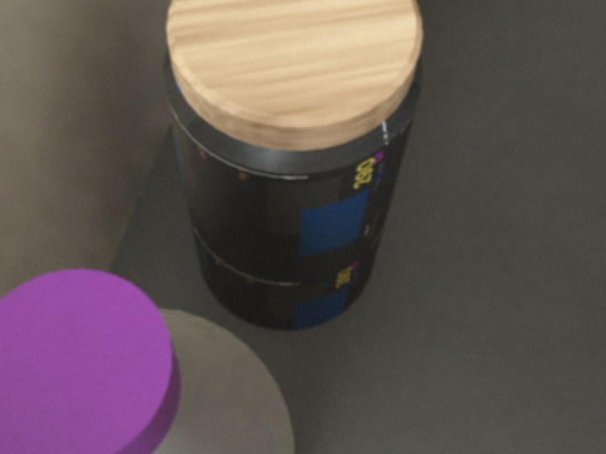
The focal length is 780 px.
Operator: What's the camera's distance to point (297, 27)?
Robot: 21.8cm.
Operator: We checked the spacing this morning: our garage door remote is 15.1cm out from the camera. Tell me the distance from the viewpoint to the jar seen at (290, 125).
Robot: 20.4cm.
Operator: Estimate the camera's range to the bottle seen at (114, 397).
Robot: 10.9cm.
